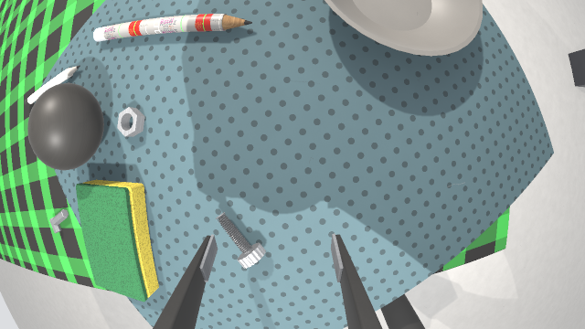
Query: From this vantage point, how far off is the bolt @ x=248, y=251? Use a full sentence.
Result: The bolt @ x=248, y=251 sits 6 inches from the camera.
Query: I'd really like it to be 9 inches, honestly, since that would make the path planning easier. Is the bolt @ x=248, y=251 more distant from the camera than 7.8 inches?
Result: No
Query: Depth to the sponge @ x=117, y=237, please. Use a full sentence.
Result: The depth of the sponge @ x=117, y=237 is 5.7 inches.
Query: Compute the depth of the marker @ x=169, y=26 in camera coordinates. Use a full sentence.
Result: In camera coordinates, the marker @ x=169, y=26 has a depth of 5.6 inches.
